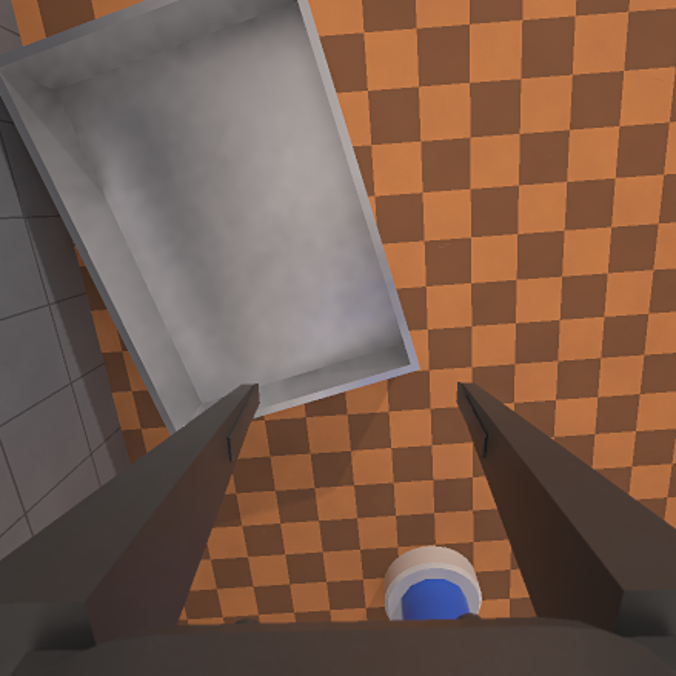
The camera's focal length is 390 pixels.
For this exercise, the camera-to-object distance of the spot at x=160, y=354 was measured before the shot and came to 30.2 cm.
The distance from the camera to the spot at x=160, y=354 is 30.2 cm.
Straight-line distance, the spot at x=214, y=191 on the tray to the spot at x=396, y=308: 15.7 cm.
